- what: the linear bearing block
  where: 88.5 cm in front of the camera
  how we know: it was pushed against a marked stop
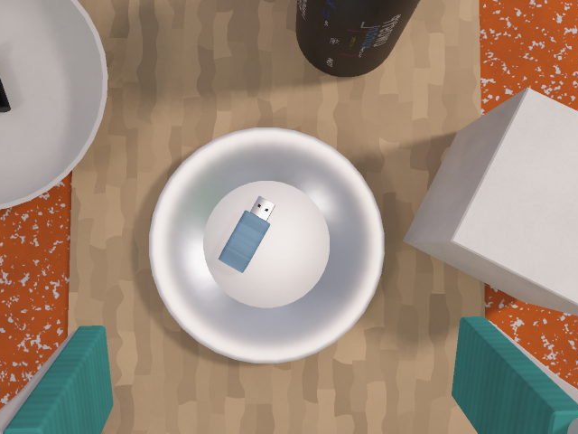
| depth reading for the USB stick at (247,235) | 28.2 cm |
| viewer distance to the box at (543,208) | 21.2 cm |
